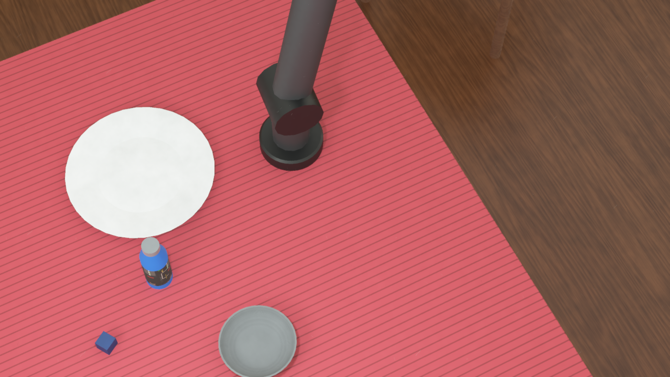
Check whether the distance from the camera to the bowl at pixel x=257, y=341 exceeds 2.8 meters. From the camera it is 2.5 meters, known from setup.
no
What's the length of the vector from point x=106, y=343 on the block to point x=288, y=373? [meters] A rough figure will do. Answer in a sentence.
A straight line from point x=106, y=343 on the block to point x=288, y=373 would be 0.4 meters long.
